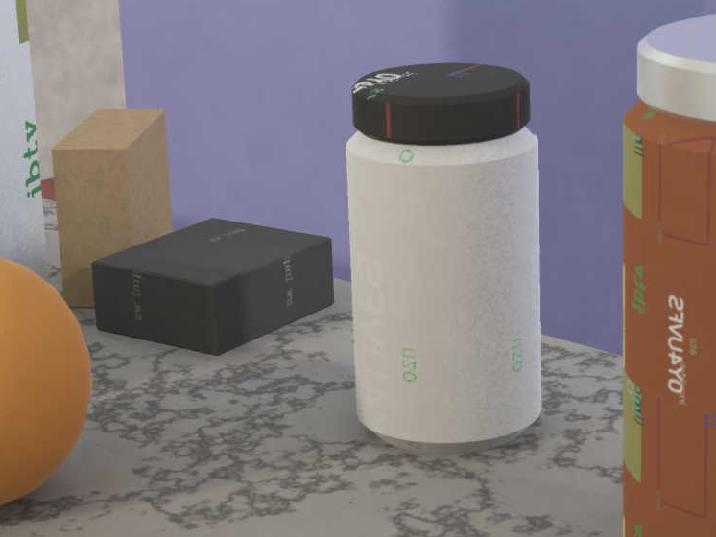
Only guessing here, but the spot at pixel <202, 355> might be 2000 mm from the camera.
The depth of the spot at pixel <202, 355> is 757 mm.
